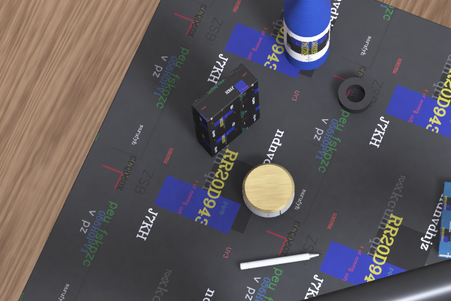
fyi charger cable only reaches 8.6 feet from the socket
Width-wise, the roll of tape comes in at 0.2 feet.
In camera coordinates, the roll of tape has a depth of 9.4 feet.
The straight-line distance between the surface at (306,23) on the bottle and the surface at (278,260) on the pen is 1.3 feet.
